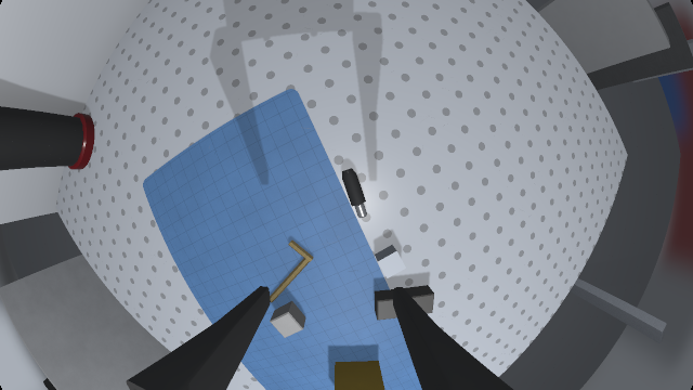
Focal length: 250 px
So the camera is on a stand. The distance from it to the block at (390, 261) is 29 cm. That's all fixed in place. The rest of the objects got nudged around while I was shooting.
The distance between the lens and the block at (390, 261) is 29 cm.
